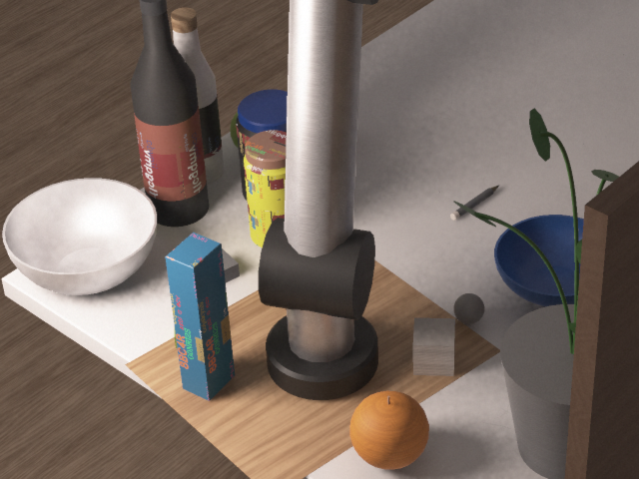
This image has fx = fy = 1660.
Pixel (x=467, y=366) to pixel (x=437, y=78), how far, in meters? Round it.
Just about 0.6 m.

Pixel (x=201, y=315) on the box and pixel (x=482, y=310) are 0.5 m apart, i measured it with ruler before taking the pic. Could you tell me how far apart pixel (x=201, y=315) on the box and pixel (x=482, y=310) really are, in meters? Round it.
I get 0.5 m.

